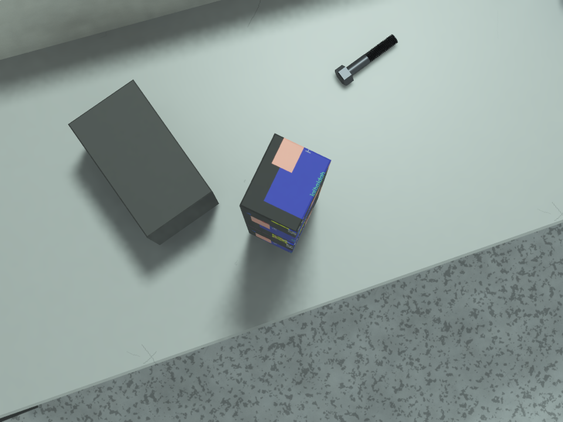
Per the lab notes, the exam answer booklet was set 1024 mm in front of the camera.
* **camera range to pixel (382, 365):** 1617 mm.
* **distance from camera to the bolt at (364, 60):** 767 mm.
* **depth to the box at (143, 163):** 692 mm.
